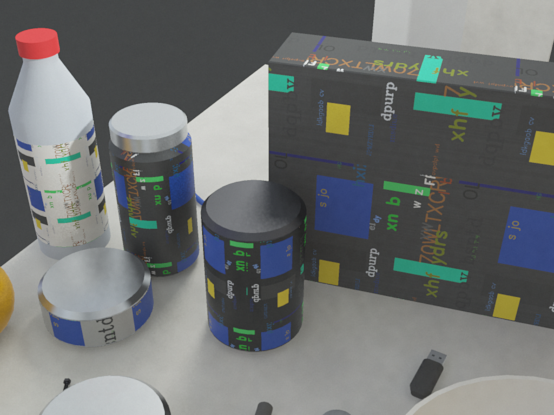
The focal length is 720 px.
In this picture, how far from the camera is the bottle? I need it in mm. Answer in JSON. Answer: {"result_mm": 563}
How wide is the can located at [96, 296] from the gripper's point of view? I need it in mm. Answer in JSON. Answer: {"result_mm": 82}
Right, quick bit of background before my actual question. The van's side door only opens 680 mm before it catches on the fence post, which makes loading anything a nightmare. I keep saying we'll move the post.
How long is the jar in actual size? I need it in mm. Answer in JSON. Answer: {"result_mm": 143}
